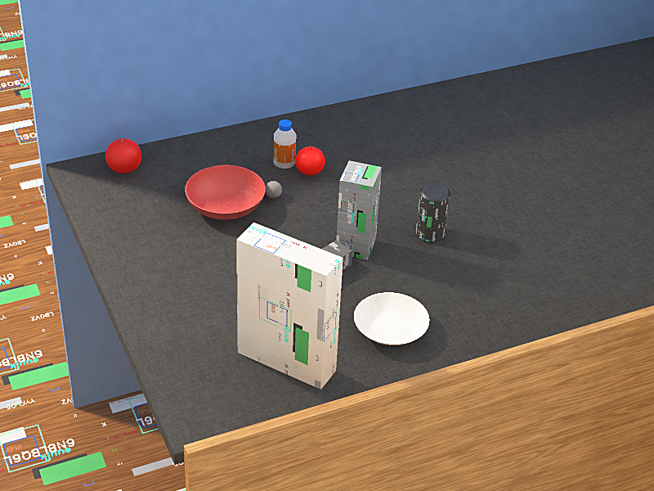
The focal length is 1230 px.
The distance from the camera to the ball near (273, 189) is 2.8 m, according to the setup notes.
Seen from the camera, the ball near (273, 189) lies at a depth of 2.8 m.
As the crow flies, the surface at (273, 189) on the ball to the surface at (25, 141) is 1.9 m.
